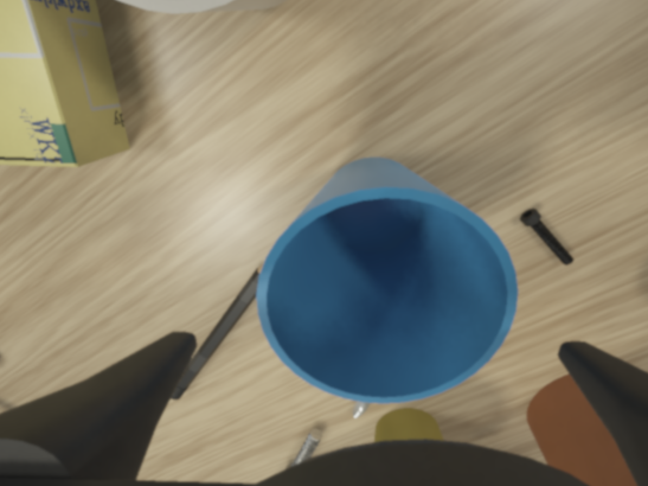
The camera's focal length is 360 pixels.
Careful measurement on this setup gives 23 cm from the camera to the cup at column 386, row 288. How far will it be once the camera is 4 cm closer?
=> 19 cm
